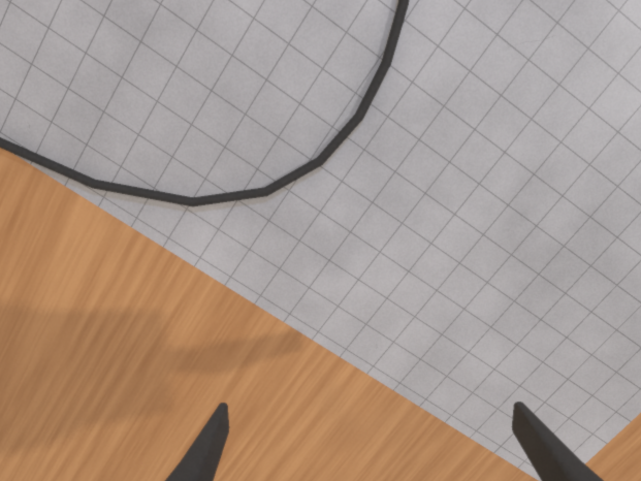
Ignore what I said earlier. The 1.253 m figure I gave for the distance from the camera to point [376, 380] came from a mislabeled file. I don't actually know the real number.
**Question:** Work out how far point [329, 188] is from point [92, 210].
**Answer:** Roughly 0.097 m in a straight line.

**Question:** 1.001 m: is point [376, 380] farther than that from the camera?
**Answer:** no

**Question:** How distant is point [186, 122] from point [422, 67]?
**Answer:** About 0.091 m apart.

